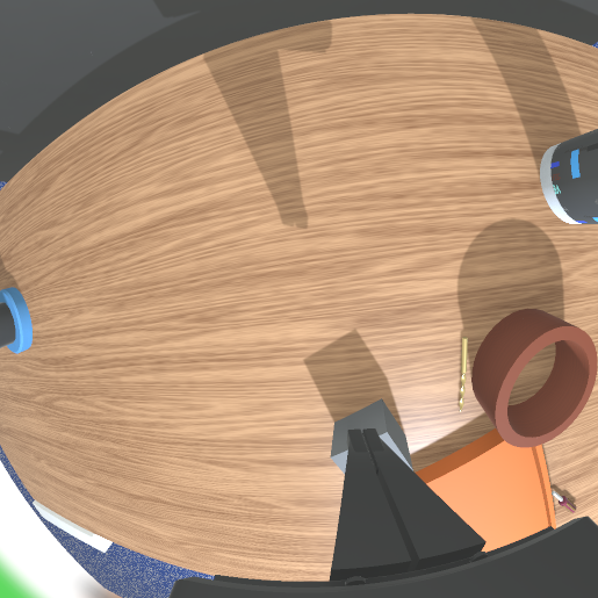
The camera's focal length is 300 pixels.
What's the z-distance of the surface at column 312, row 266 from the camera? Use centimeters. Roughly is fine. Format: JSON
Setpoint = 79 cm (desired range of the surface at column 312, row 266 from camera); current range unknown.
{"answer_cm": 20}
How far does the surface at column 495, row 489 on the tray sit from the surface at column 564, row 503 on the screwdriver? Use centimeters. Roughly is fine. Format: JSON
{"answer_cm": 13}
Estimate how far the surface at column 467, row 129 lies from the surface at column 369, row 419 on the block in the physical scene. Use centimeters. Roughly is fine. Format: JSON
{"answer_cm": 22}
